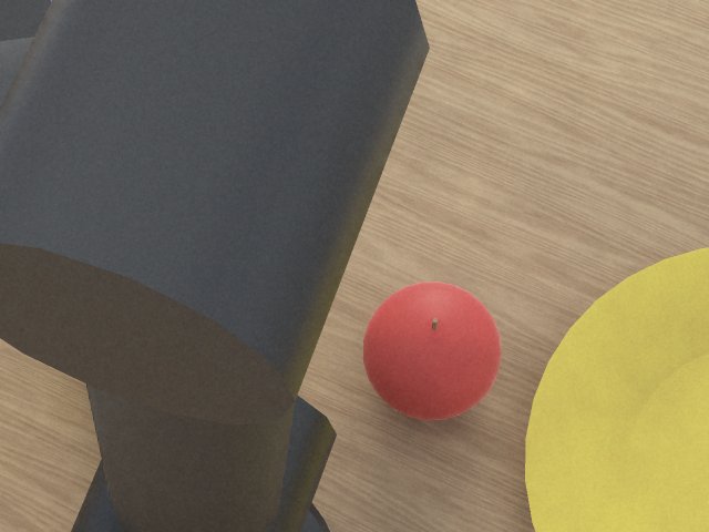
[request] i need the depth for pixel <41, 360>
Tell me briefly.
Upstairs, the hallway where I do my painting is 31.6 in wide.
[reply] About 17.8 in.
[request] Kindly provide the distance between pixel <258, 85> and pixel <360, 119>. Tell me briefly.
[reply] Roughly 1.2 in.
